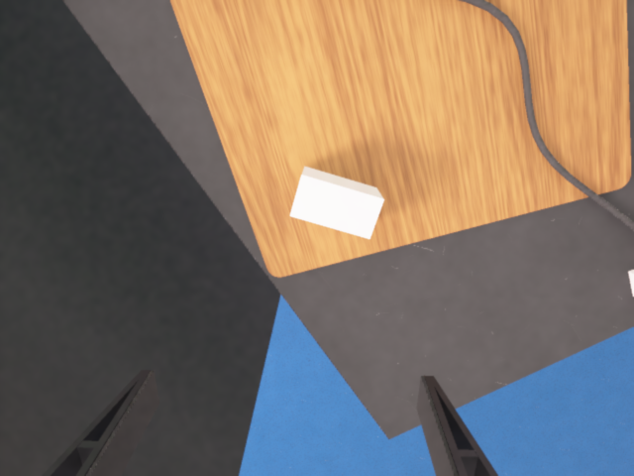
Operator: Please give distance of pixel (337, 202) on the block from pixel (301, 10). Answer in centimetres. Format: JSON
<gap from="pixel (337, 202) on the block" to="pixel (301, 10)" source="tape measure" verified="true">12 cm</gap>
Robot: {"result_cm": 12}
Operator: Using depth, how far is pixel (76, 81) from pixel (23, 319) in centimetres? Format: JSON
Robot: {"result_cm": 41.4}
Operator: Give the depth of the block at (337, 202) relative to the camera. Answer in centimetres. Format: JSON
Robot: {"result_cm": 23.7}
